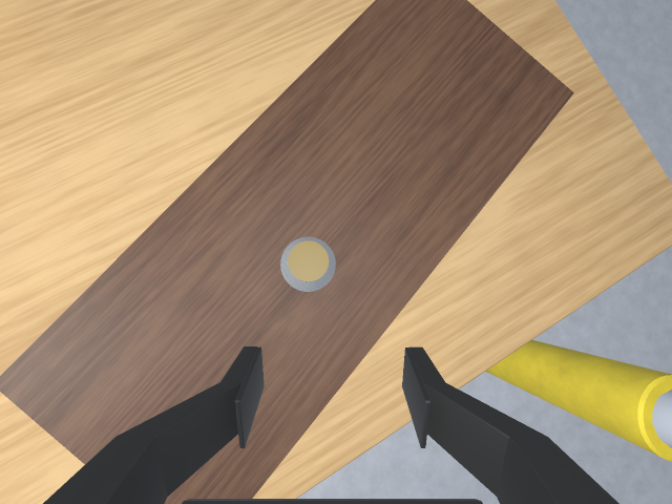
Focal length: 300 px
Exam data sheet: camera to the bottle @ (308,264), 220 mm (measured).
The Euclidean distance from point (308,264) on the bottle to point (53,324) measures 276 mm.
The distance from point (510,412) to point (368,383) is 1290 mm.
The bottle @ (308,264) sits 220 mm from the camera.
